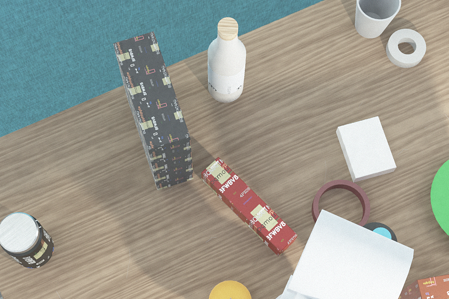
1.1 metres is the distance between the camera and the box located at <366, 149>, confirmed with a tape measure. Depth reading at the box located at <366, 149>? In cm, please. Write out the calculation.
Distance = 110.0 cm (as stated)
So the depth is 110.0 cm.
